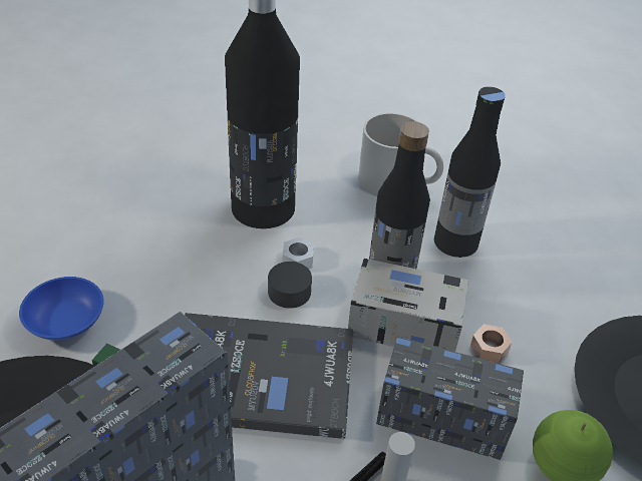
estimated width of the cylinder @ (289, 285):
5.2 cm
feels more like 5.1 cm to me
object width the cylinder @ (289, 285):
5.2 cm
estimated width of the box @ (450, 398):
13.1 cm
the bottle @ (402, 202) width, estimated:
5.6 cm
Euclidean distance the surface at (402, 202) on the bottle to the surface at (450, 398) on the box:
22 cm
